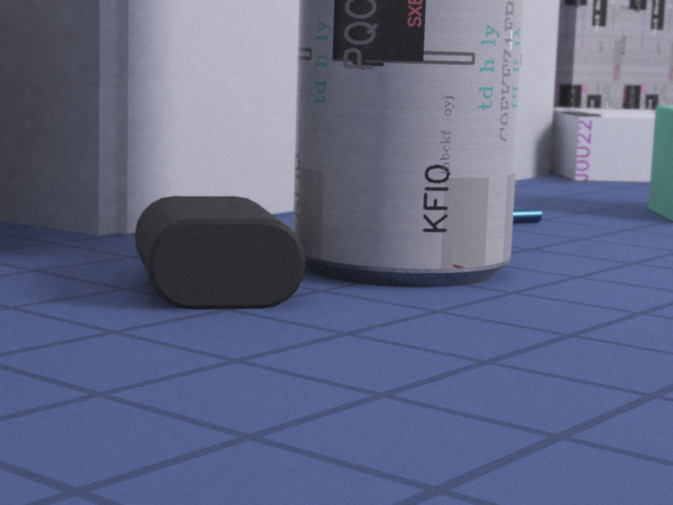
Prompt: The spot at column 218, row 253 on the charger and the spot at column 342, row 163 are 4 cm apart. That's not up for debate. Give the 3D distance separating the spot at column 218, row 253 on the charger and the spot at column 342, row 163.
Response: 4 cm

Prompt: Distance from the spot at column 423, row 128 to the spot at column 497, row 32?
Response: 2.5 cm

